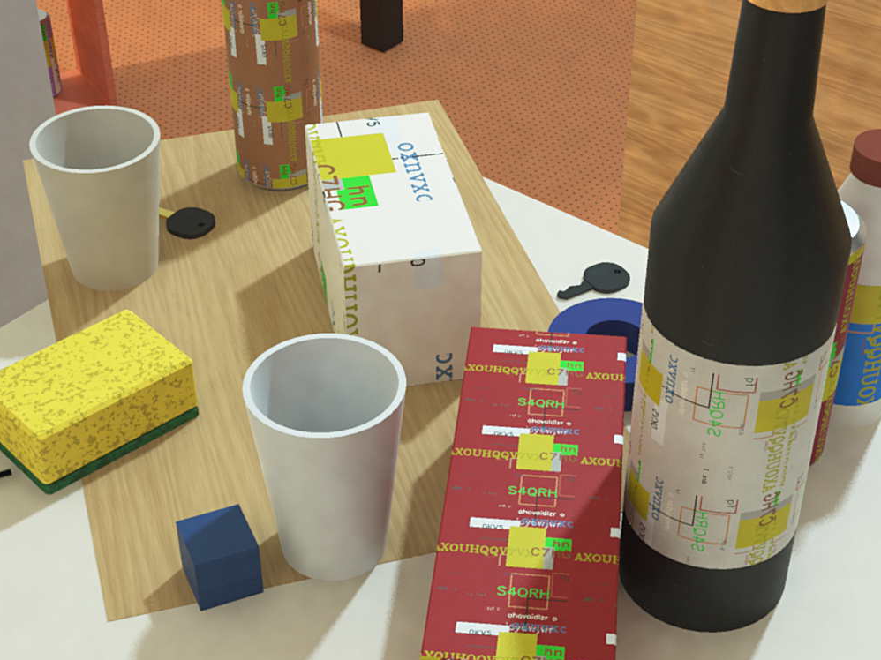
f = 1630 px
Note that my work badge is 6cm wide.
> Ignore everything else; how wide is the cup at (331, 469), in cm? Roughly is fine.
6cm.
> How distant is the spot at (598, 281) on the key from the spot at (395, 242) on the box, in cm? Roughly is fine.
15cm.
